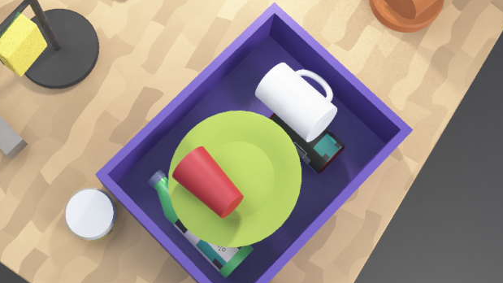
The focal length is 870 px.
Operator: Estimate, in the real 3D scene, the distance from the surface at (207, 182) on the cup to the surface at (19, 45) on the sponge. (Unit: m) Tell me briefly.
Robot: Straight line: 0.35 meters.
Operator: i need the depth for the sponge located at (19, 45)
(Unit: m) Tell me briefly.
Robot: 1.24 meters from the camera.
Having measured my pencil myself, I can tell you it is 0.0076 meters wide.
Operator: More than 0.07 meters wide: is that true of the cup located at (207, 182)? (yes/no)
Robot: no
